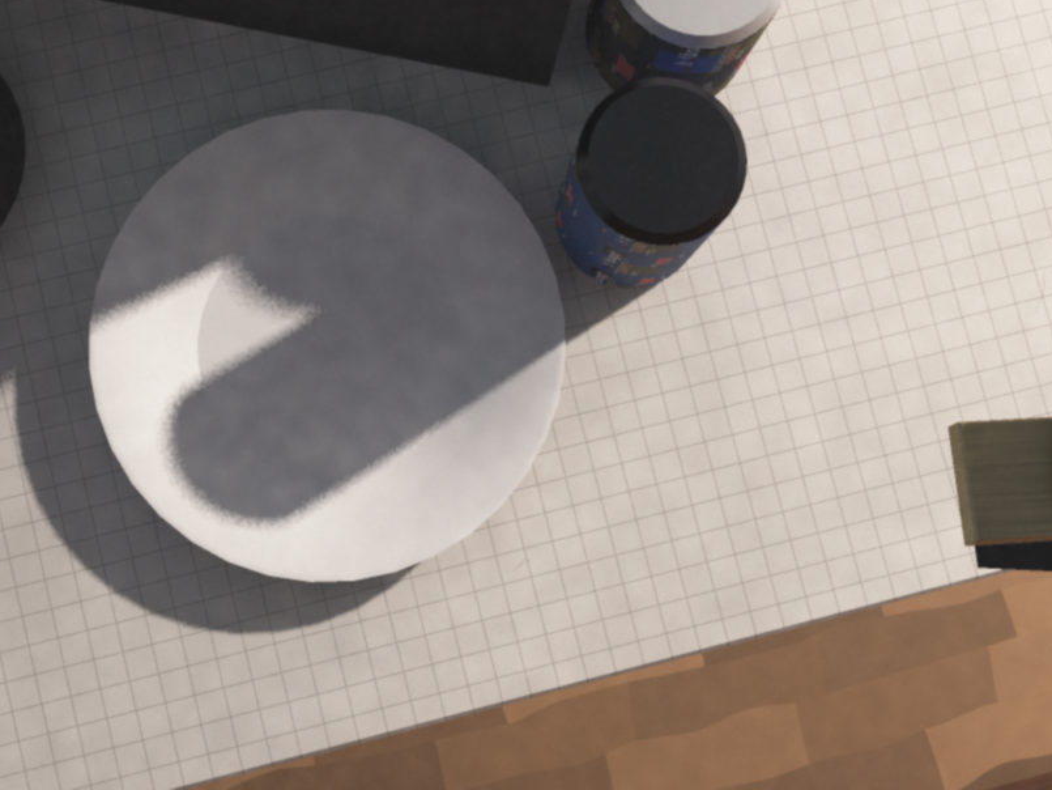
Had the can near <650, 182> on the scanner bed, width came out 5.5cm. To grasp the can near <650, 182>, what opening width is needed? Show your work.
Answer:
Actual span ~ 5.5 cm (as stated)
There's nothing to calculate: the width is 5.5 cm.
